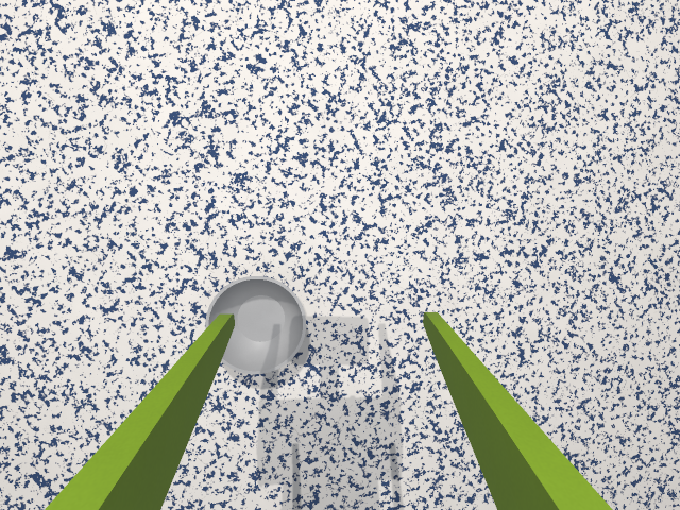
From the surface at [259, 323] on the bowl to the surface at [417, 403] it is 190 millimetres.
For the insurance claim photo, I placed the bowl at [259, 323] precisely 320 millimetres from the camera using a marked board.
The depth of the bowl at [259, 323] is 320 millimetres.
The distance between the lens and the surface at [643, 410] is 364 millimetres.
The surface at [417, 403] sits 341 millimetres from the camera.
